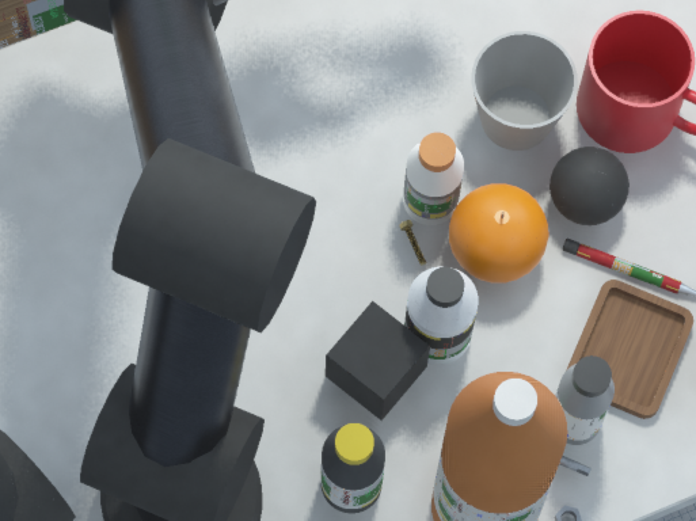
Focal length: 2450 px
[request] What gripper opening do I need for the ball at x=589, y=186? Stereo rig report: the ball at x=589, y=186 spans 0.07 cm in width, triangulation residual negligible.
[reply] I think there's been a mix-up: it looks like 0.07 meters, not 0.07 cm.
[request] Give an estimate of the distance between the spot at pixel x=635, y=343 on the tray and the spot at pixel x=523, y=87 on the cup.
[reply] 0.25 meters
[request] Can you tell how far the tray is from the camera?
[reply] 2.05 meters
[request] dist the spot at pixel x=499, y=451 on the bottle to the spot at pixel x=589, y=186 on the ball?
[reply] 0.36 meters
